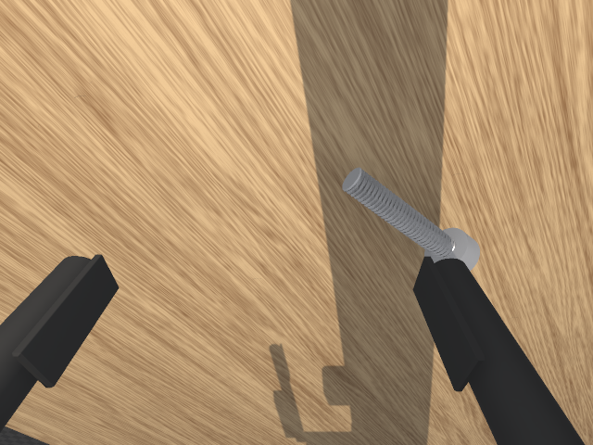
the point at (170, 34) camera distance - 17 centimeters
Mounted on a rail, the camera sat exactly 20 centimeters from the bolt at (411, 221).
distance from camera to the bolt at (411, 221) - 20 centimeters
